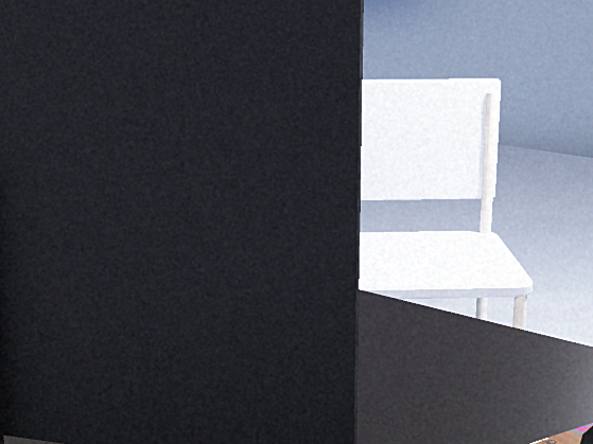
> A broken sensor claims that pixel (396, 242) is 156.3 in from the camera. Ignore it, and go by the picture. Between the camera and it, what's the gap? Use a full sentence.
Pixel (396, 242) sits 108.8 in from the camera.
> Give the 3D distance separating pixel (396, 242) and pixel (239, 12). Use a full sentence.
The segment joining pixel (396, 242) and pixel (239, 12) has a length of 84.6 in.
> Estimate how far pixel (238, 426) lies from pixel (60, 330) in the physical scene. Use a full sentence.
As the crow flies, pixel (60, 330) to pixel (238, 426) is 5.2 in.
